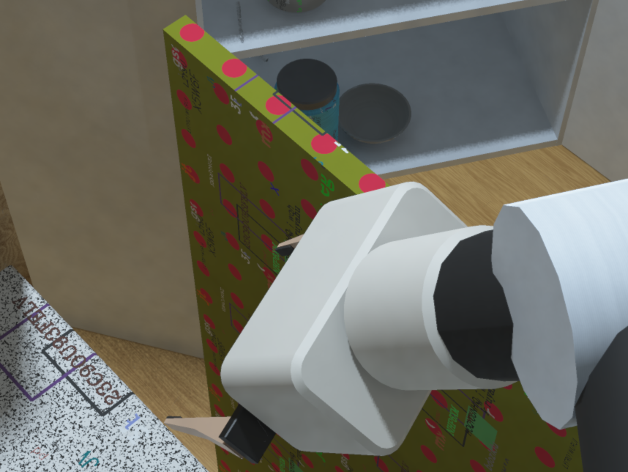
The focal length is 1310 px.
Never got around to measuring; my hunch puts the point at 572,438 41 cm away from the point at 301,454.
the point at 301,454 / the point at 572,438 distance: 46 cm
